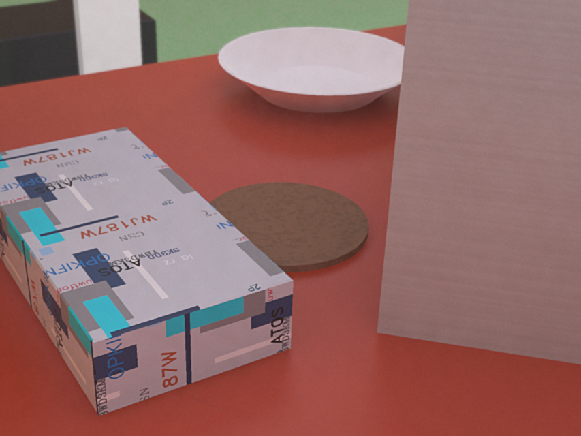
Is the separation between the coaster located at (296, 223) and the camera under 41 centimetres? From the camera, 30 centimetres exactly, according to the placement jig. Yes
